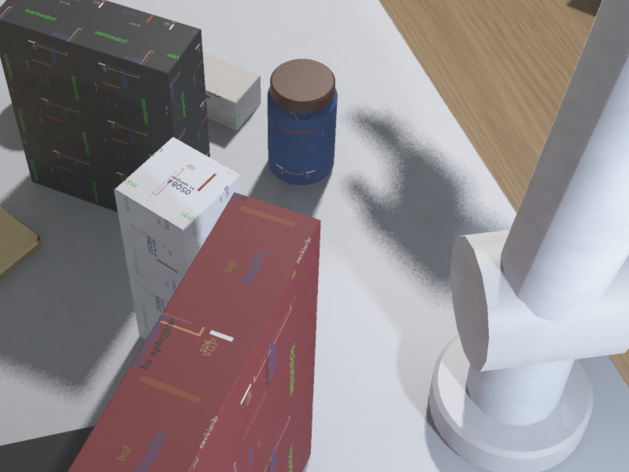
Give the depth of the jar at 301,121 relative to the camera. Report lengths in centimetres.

about 103.8 centimetres

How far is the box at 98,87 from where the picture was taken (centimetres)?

about 95.8 centimetres

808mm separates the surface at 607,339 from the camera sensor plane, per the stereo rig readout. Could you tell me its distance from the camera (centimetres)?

80.8 centimetres

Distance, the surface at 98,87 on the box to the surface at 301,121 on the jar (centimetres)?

about 19 centimetres

